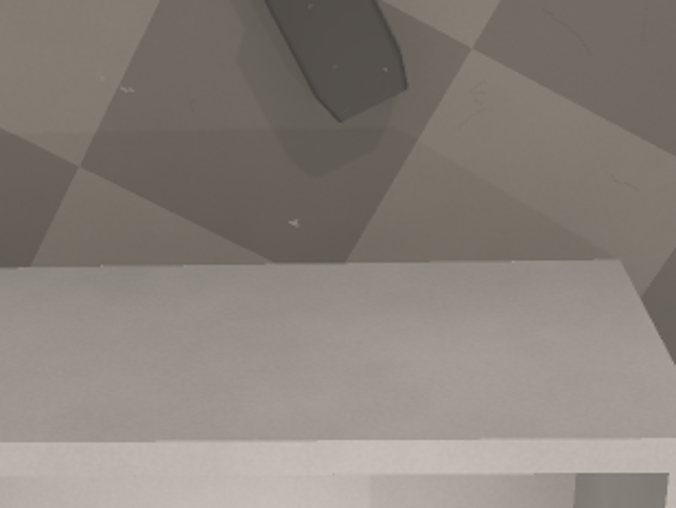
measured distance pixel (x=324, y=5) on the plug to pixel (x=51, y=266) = 7.3 cm
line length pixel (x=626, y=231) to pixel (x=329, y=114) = 5.9 cm
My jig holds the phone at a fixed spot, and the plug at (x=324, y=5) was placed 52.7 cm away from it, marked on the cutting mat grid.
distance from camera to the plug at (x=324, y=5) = 52.7 cm
